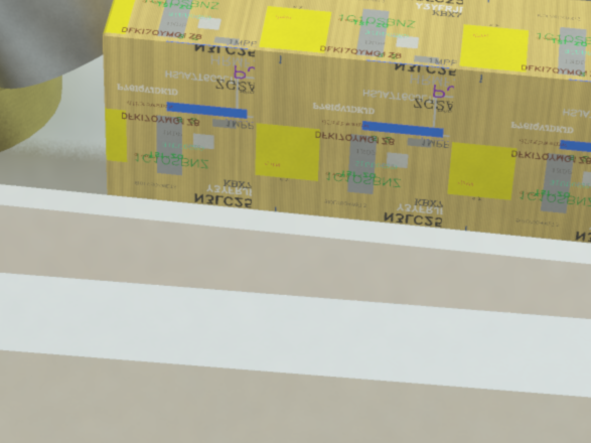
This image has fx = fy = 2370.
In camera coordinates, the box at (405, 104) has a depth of 27.6 in.
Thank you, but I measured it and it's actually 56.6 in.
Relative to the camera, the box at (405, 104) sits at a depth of 56.6 in.
